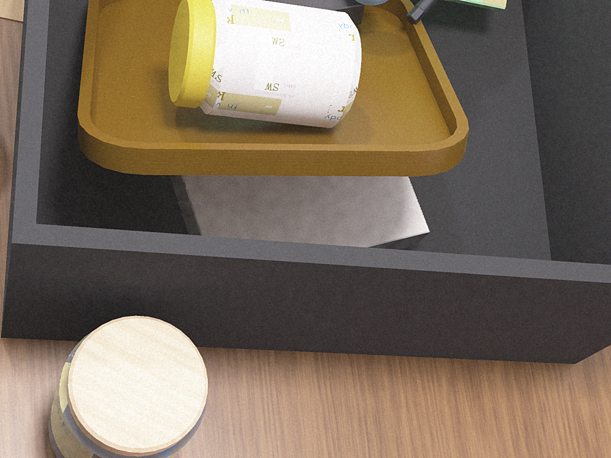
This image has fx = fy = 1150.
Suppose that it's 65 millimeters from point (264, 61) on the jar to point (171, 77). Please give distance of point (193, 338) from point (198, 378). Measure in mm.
107 millimeters
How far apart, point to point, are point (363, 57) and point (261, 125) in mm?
123 millimeters
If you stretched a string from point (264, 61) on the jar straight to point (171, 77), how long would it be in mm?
65 millimeters
